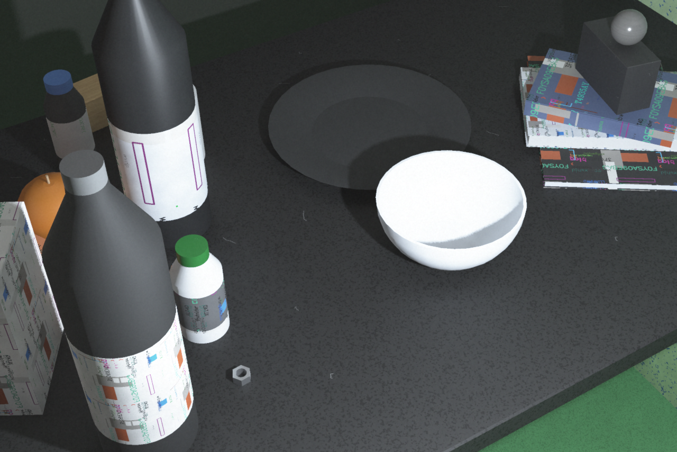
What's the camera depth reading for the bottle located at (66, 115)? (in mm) Around 1088 millimetres
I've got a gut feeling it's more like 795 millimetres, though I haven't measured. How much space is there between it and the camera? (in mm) Around 1088 millimetres
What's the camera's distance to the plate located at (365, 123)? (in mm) Around 1192 millimetres
